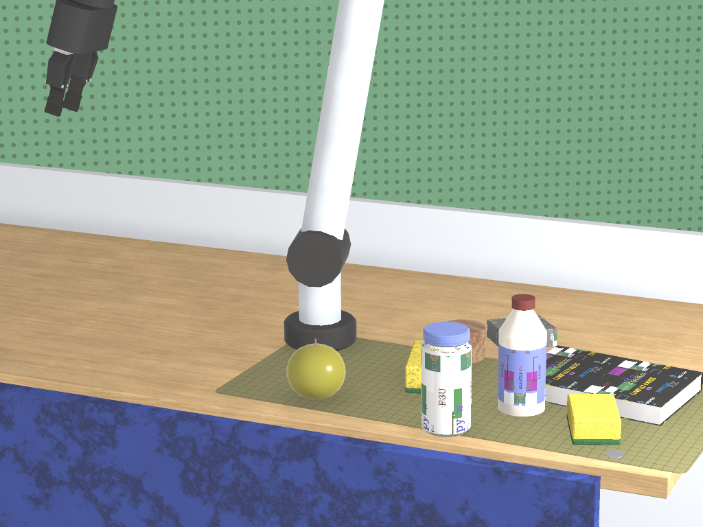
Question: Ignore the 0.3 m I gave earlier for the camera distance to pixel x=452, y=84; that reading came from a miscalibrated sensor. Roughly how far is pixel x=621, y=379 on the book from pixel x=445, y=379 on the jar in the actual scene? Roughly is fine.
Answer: approx. 0.3 m

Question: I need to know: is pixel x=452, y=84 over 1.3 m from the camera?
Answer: yes

